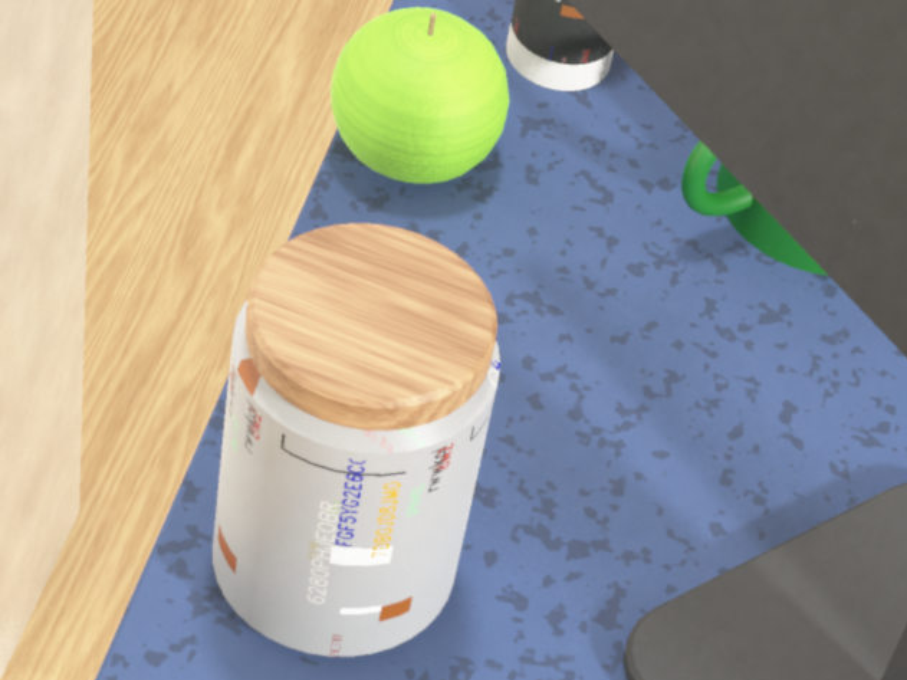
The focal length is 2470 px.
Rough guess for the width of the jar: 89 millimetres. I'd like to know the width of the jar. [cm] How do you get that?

Distance from the camera ≈ 81.4 cm
Opposite edges: (225, 424), (480, 456)
Apparent size = √((480 − 225)² + (456 − 424)²) = 257 px
Real size = distance from the camera × apparent size ÷ focal length = 81.4 × 257 ÷ 2470 = 8.5 cm
